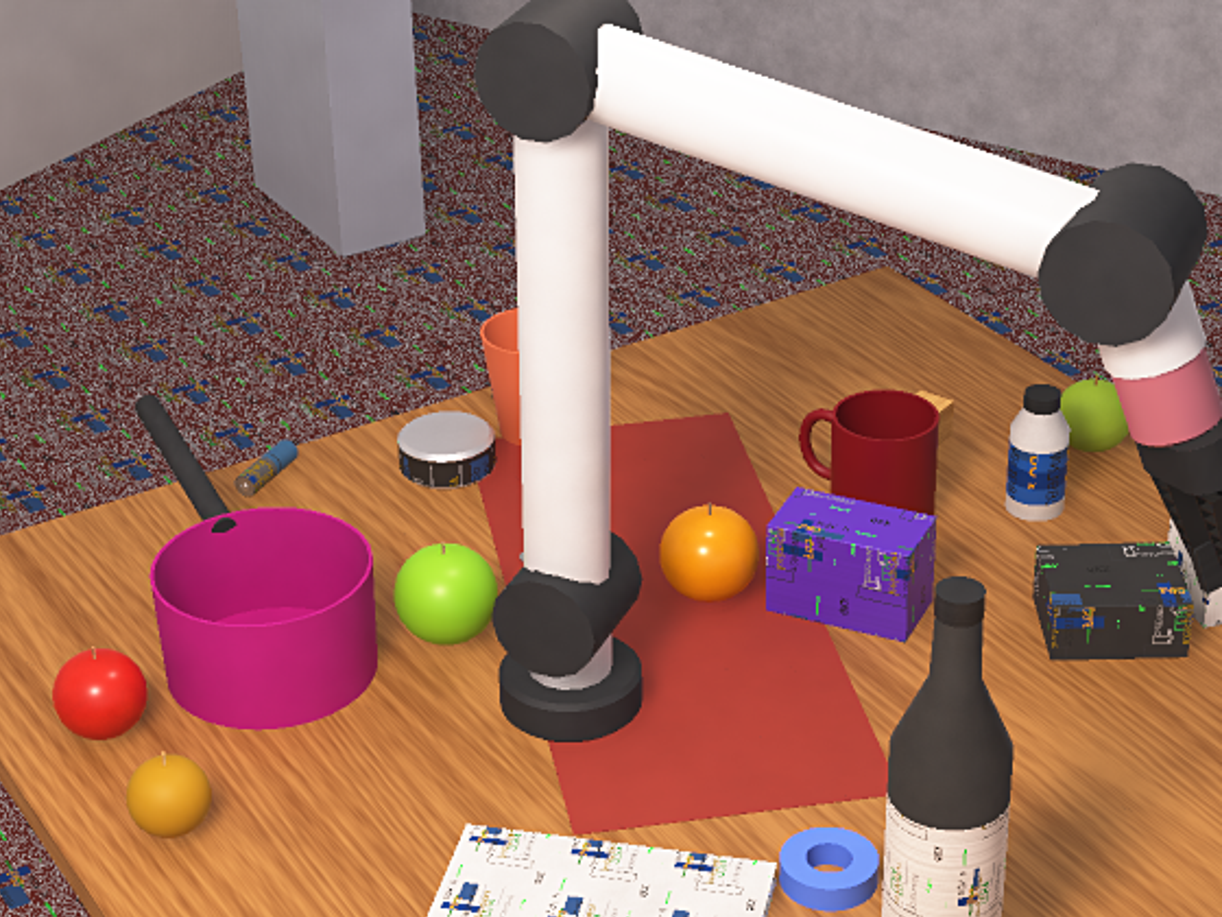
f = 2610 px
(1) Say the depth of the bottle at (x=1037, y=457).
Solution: Depth: 7.1 feet.
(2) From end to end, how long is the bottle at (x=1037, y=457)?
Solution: close to 0.4 feet
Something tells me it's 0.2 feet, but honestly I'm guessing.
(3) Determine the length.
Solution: Somewhere around 0.4 feet.
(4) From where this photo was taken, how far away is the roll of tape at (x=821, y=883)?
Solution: It's roughly 5.8 feet from the lens.
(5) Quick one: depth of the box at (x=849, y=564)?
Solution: It's roughly 6.6 feet from the lens.
